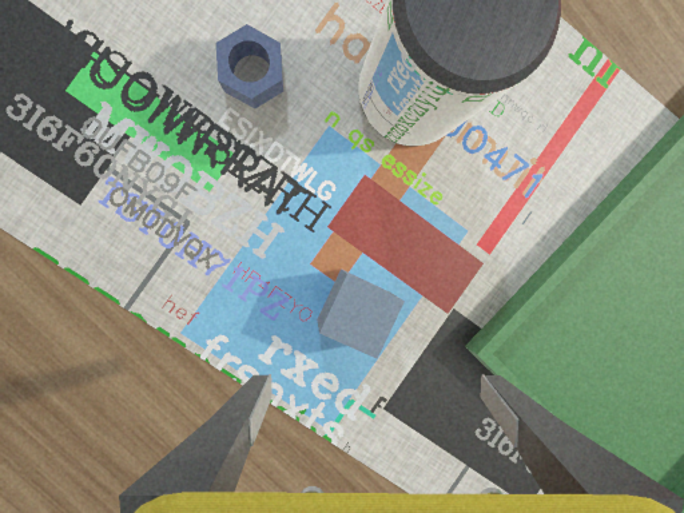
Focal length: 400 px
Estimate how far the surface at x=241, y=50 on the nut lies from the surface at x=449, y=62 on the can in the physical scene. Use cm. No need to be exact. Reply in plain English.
Estimated: 15 cm.
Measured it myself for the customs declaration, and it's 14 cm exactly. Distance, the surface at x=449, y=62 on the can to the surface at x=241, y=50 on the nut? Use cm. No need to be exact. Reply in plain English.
I get 14 cm.
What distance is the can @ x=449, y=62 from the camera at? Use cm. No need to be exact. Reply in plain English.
16 cm.
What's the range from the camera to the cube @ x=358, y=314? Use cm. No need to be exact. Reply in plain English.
Depth: 23 cm.
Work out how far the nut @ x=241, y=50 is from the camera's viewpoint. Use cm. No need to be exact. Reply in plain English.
Depth: 24 cm.
